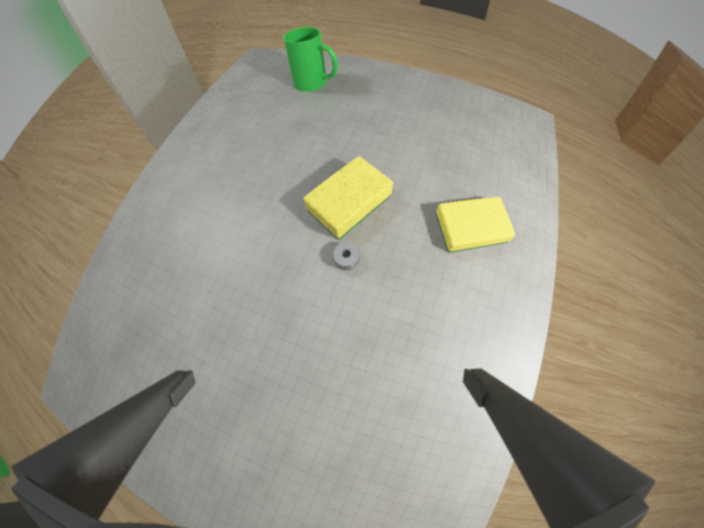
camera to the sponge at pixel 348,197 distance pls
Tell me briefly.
I'd say 397 mm.
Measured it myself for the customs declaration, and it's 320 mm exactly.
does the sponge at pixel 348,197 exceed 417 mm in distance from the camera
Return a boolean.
false
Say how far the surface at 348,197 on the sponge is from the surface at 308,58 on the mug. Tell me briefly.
Straight line: 237 mm.
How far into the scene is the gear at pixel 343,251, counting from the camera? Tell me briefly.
317 mm from the camera.
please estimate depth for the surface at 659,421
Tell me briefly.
659 mm.
